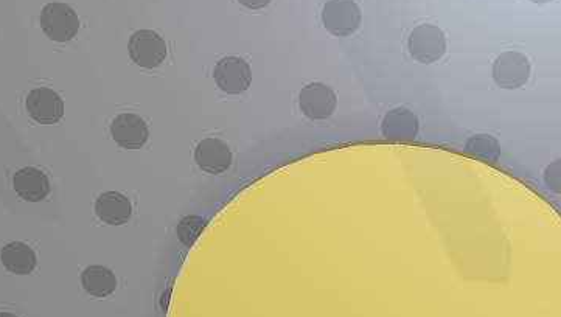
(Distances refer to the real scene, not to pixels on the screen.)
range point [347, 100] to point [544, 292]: 57 millimetres
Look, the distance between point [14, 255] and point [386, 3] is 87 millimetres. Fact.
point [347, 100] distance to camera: 135 millimetres
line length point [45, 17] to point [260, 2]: 38 millimetres
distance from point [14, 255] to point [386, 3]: 87 millimetres
